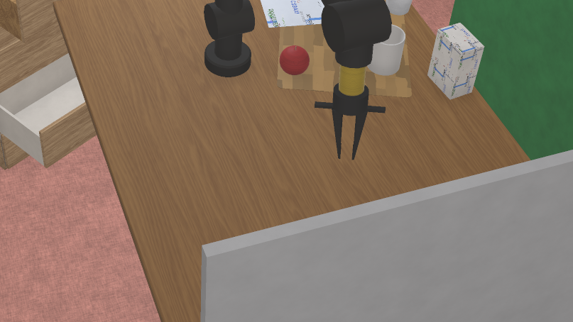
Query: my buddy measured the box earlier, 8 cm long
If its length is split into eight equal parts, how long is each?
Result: 1 cm
